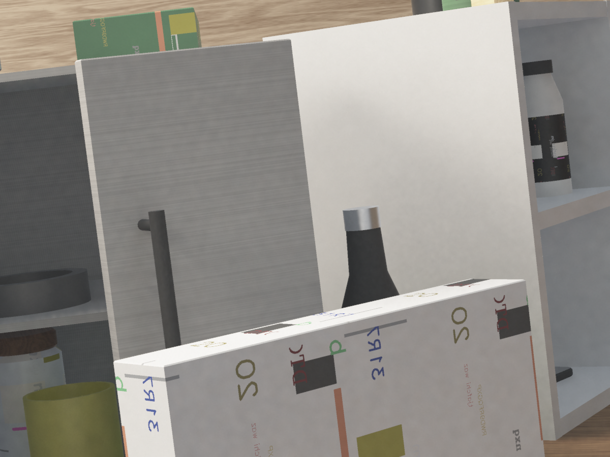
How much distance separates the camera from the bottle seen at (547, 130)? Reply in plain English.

Depth: 153.7 cm.

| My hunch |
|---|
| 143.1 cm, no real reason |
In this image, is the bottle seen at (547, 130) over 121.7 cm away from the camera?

yes

